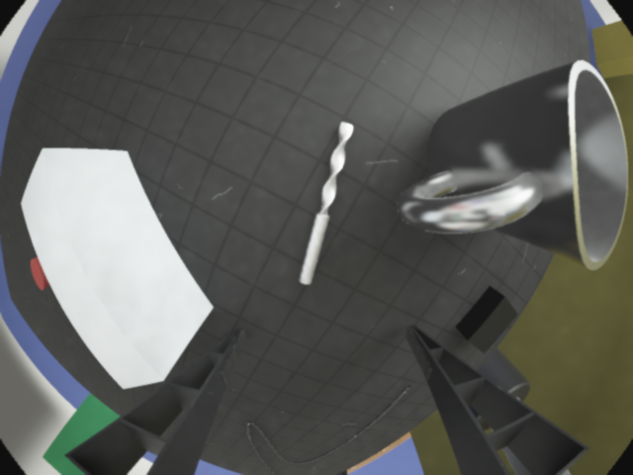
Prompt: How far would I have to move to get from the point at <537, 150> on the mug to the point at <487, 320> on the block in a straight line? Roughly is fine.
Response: 12 cm.

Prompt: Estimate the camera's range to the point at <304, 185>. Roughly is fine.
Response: 11 cm.

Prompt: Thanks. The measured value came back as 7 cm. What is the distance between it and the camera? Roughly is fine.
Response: 7 cm.

